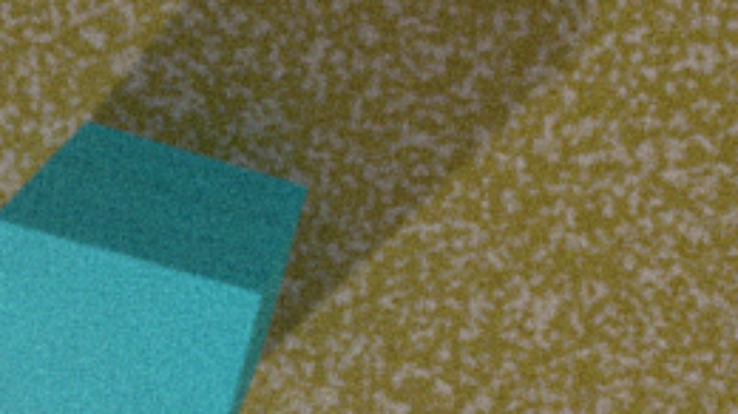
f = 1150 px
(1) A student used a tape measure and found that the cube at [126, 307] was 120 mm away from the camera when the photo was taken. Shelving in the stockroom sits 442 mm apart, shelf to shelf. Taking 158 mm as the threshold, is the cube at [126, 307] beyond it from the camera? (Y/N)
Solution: N
